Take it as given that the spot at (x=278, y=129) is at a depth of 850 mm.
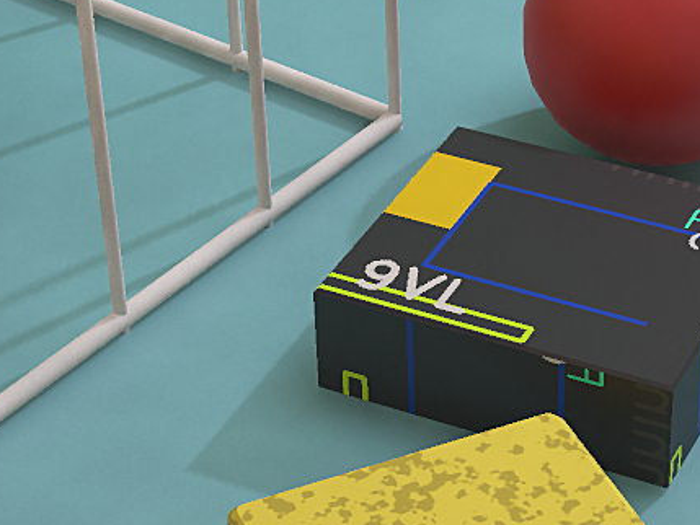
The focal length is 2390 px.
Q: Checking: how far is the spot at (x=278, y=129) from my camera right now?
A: 850 mm
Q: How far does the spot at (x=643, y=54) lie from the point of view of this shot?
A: 768 mm
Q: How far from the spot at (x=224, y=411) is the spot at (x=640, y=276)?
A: 131 mm
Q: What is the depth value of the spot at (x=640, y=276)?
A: 707 mm
